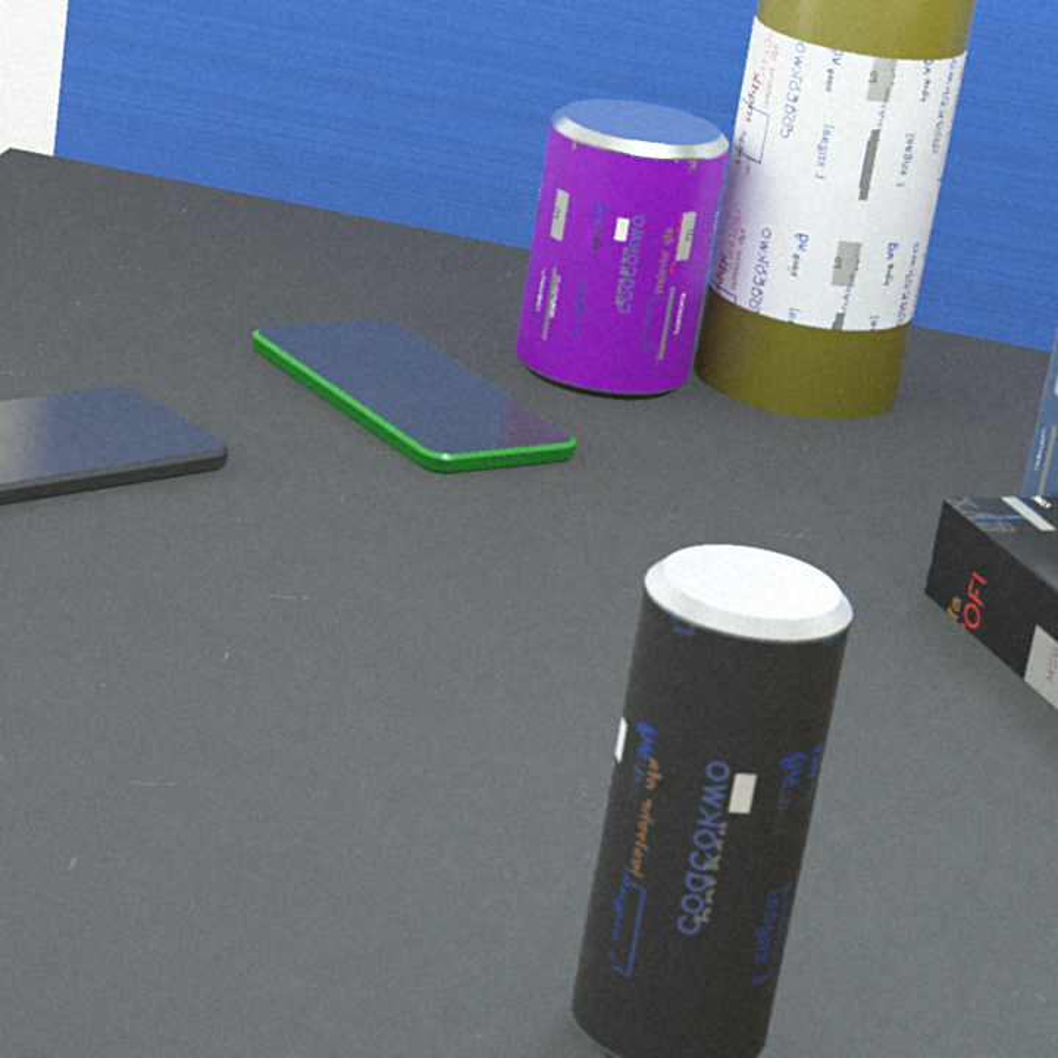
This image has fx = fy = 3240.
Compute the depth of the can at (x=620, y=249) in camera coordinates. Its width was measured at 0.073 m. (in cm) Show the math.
Physical size = 7.3 cm (as stated)
Edge pixels: (533, 235), (707, 264)
Apparent size = √((707 - 533)² + (264 - 235)²) = 176 px
Distance from the camera = focal length · physical size / apparent size = 3240 · 7.3 / 176 = 134.4 cm
